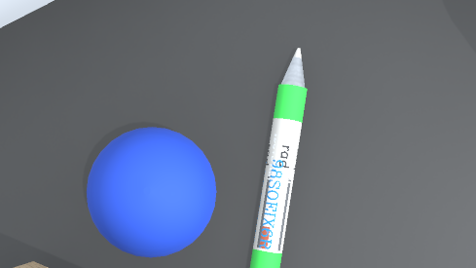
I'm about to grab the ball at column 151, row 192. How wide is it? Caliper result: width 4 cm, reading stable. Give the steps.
True span = 4.0 cm (given)
There's nothing to calculate: the width is 4.0 cm.
